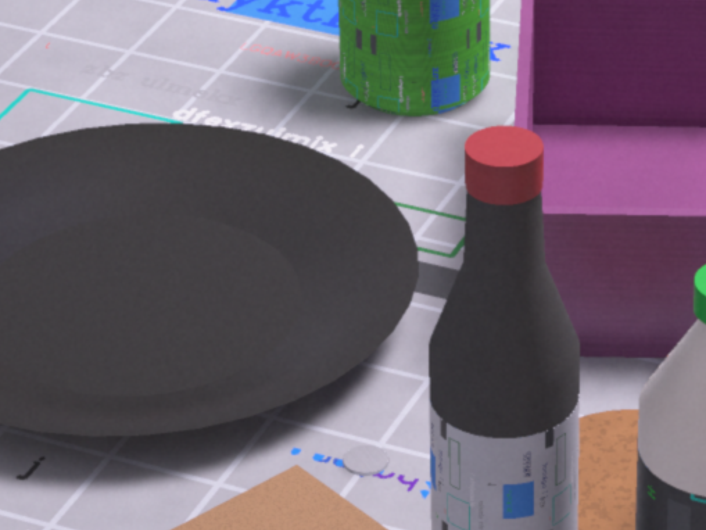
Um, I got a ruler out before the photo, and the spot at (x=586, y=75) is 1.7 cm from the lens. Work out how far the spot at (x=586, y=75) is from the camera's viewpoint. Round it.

That 1.7 cm doesn't fit this picture. I'd estimate 1.7 m.

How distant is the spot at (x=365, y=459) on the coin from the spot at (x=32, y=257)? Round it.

roughly 0.2 m

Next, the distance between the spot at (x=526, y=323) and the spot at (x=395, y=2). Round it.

roughly 0.4 m

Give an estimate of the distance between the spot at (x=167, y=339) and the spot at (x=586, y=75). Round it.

roughly 0.3 m

